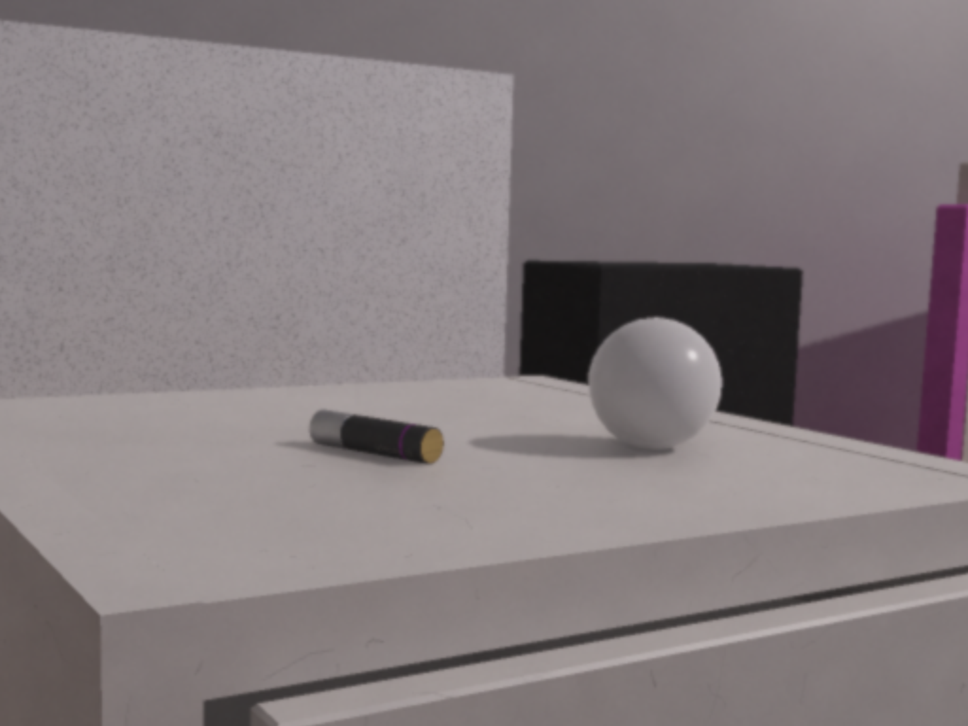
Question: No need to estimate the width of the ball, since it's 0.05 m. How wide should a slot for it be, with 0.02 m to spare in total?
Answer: 0.07 m

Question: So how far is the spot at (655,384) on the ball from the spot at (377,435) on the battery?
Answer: 0.106 m

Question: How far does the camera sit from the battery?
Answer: 0.456 m

